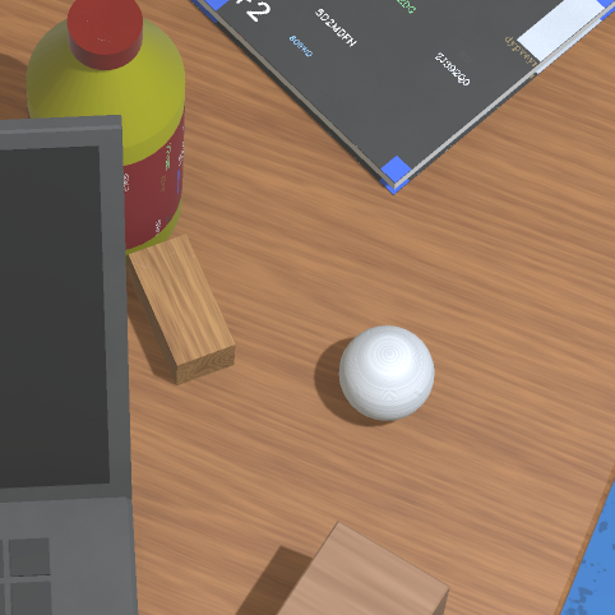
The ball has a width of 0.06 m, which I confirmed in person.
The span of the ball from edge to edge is 0.06 m.
